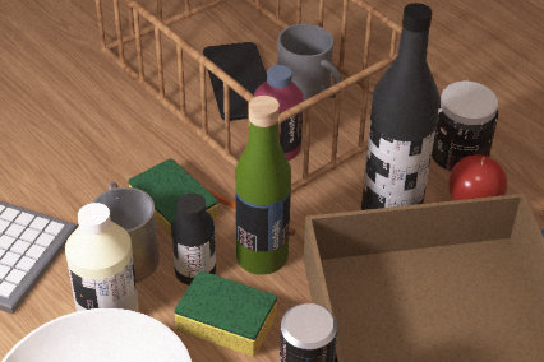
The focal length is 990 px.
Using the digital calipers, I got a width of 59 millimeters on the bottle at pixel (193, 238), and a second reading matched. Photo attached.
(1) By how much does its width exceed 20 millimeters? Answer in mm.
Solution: 39
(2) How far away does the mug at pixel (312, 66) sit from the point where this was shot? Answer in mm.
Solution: 1809
